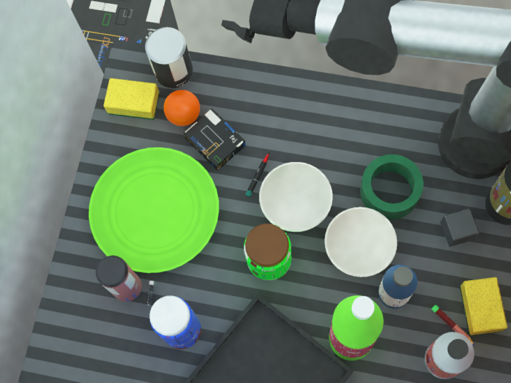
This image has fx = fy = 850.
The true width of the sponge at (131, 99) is 0.07 metres.
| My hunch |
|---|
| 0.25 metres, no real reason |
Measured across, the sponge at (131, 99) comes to 0.07 metres.
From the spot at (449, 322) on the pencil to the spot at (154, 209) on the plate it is 0.56 metres.
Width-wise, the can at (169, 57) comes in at 0.07 metres.
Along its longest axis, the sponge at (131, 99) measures 0.1 metres.
